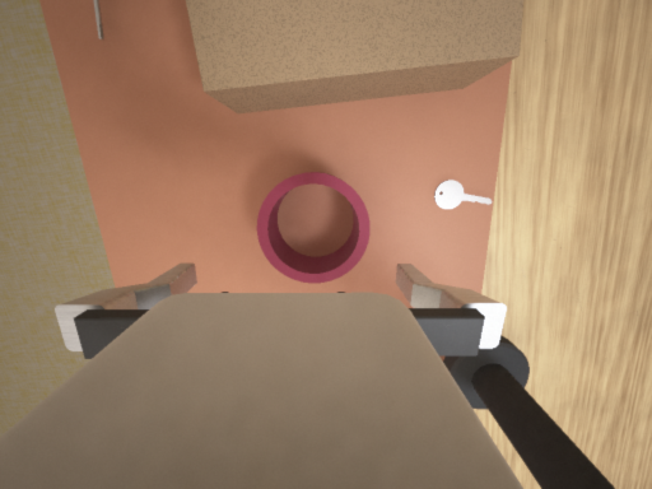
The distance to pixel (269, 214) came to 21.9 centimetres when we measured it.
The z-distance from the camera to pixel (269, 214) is 21.9 centimetres.
